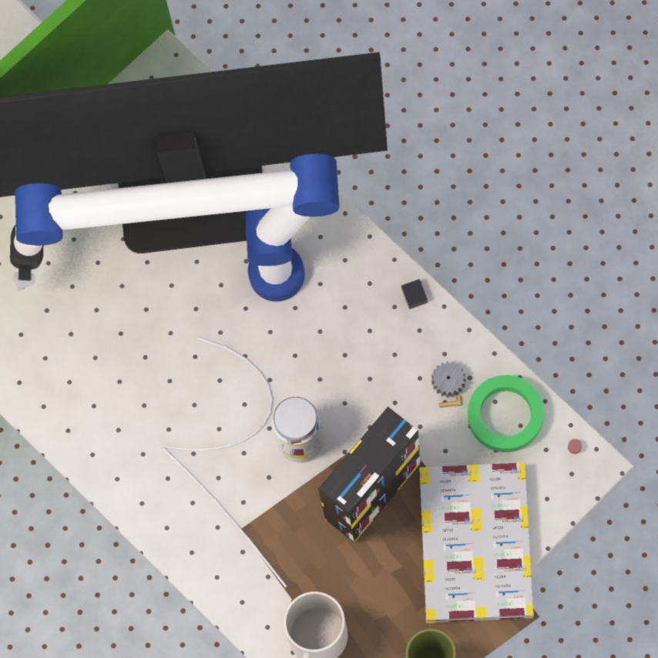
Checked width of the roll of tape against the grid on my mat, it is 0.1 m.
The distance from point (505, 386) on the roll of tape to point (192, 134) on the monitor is 0.5 m.
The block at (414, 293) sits 3.8 m from the camera.
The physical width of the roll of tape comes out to 0.1 m.
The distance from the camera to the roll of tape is 3.7 m.
